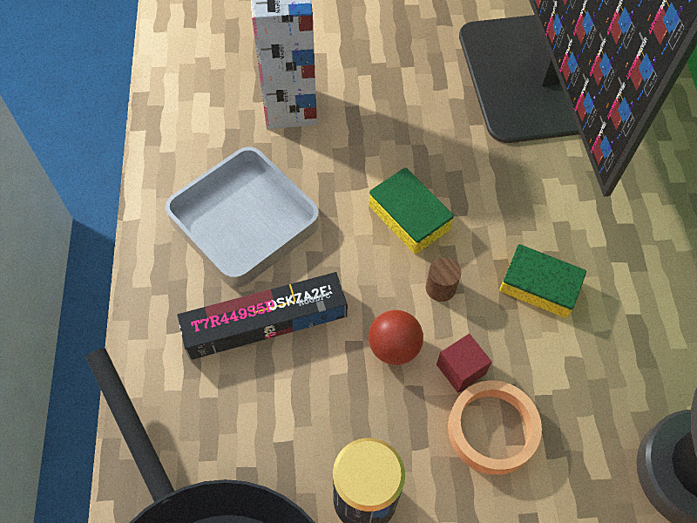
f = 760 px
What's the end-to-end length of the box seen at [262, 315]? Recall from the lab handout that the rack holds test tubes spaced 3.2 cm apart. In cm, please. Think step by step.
Distance from the camera ≈ 85.2 cm
Edges: (182, 337), (343, 294)
Span in the image = √((343 - 182)² + (337 - 294)²) = 167 px
True span = distance from the camera · span in the image / focal length = 85.2 · 167 / 760 = 18.7 cm
